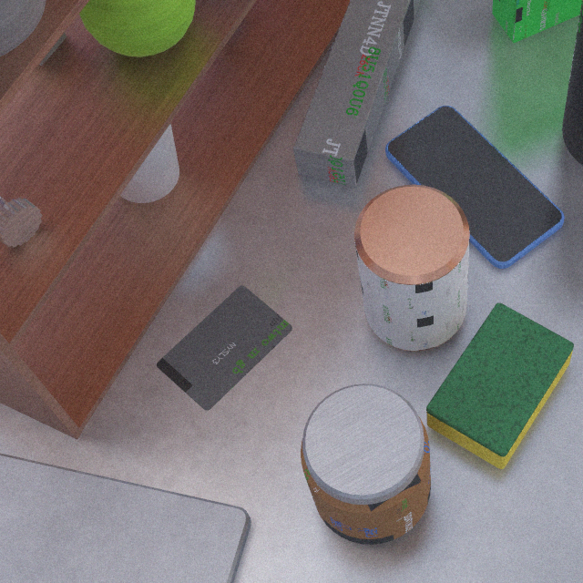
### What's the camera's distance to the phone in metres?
0.85 meters

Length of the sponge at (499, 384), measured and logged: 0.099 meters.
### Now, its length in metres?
0.099 meters

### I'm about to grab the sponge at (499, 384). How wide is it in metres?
0.064 meters

